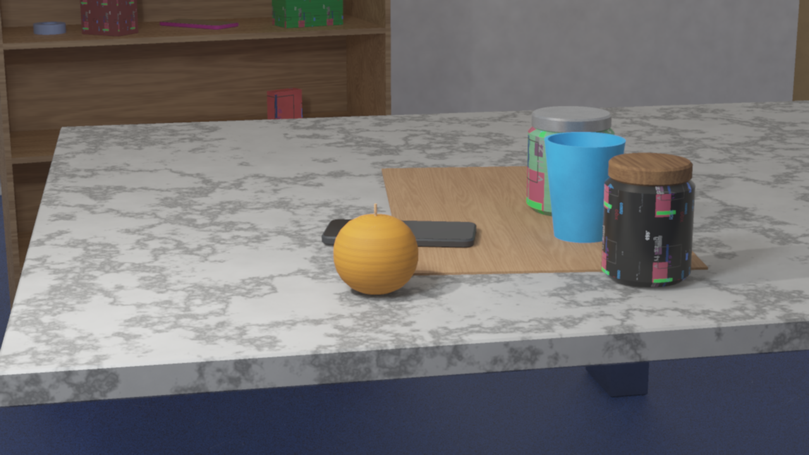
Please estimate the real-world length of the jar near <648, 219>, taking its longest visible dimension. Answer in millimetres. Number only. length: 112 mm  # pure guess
115
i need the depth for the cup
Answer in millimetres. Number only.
1274
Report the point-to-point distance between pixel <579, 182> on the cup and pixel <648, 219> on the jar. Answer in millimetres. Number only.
145
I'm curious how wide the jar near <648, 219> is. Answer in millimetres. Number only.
74
